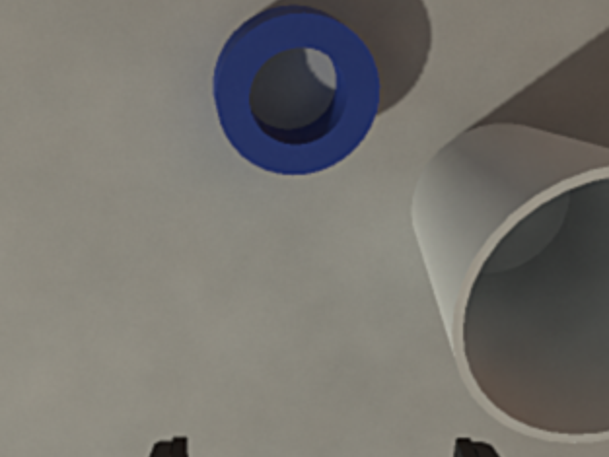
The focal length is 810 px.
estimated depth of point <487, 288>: 0.307 m
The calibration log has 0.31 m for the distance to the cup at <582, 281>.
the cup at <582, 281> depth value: 0.31 m
